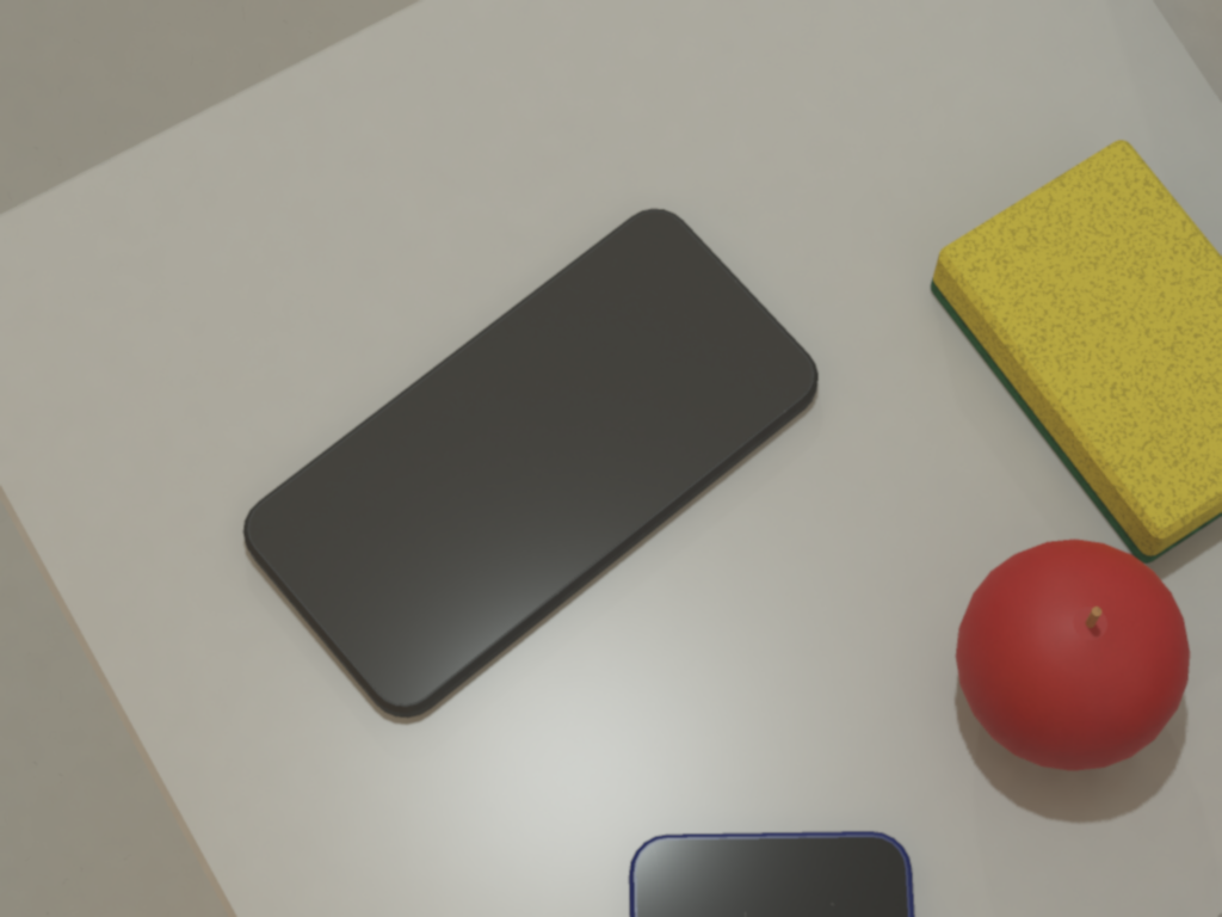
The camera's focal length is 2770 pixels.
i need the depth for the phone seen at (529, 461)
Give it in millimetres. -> 780
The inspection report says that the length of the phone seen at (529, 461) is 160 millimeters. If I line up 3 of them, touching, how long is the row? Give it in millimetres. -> 480
